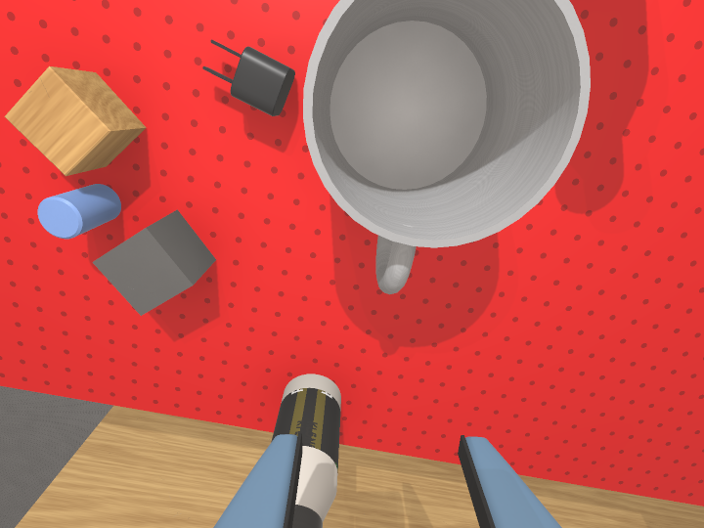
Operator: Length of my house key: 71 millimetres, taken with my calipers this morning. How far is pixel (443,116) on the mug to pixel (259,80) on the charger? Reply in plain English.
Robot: Estimated: 97 millimetres.
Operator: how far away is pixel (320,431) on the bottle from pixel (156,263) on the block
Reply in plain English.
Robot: About 135 millimetres.
